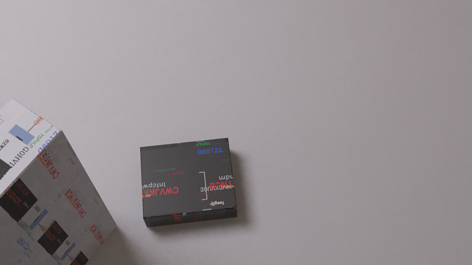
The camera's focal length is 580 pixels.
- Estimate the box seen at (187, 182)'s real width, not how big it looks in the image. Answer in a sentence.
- In reality, the box seen at (187, 182) is 7.7 cm wide.
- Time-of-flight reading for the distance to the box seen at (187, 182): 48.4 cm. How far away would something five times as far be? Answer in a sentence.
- Going by the figure you gave, it's 242 cm.
